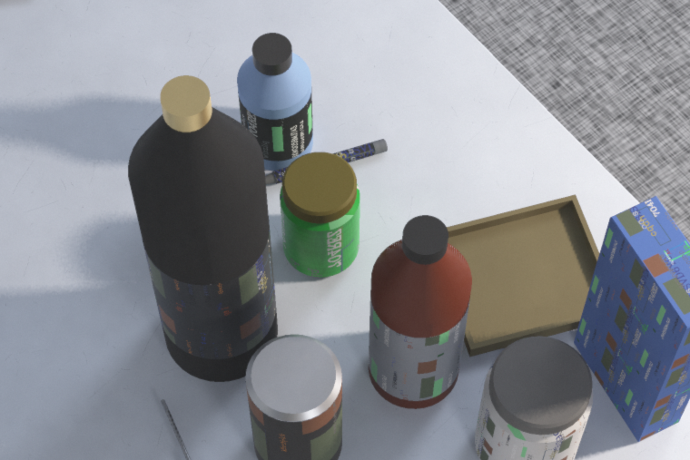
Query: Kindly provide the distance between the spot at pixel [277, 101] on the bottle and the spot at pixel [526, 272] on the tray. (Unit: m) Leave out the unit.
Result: 0.23
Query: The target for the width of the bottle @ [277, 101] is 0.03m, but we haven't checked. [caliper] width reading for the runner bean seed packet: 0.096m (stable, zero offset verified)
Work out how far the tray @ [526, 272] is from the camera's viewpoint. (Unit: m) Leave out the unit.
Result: 1.26
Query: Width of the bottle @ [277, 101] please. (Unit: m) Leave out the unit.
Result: 0.06
